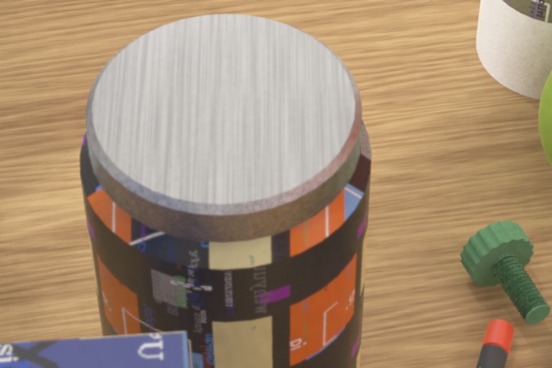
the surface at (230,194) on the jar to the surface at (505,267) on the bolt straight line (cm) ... 17.2
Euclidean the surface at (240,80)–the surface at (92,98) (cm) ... 4
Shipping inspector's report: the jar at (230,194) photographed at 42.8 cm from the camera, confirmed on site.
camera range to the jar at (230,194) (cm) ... 42.8
